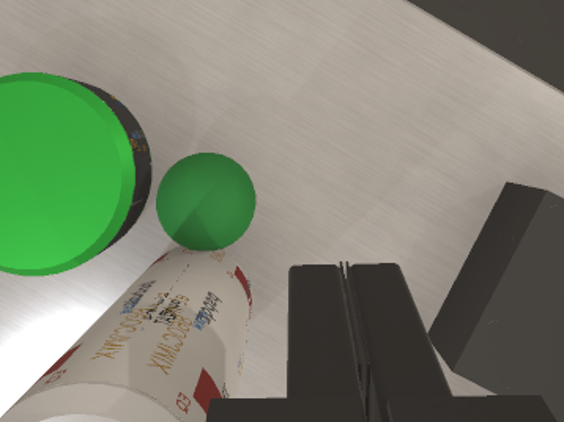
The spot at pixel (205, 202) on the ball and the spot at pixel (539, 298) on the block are 14.1 cm apart.
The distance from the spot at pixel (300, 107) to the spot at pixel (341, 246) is 7 cm.
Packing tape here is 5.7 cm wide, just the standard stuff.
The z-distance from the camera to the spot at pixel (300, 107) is 22.1 cm.
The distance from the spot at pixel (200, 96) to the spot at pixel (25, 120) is 7.5 cm.
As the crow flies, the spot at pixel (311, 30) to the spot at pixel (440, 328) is 15.2 cm.
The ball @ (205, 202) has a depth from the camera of 18.6 cm.
